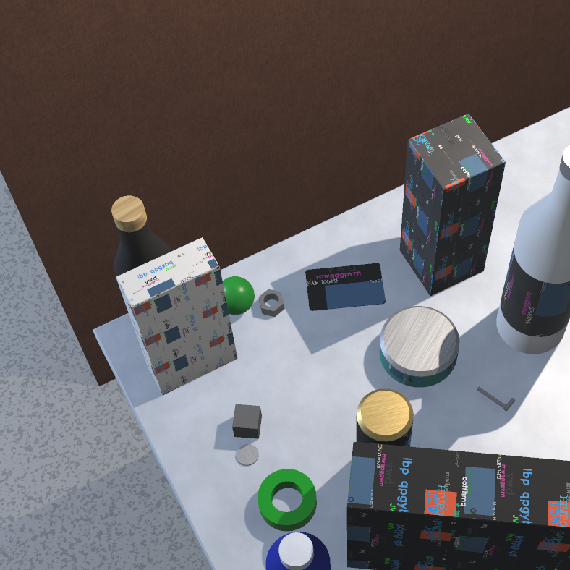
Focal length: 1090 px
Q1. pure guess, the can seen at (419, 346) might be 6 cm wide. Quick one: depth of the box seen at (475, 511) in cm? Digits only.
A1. 91.8

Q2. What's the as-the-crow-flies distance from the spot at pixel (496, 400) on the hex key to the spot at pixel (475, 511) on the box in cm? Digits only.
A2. 25.3

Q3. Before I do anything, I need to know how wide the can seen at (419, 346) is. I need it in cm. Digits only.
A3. 8.3

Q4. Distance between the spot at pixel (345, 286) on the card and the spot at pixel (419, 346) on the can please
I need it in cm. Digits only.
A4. 12.7

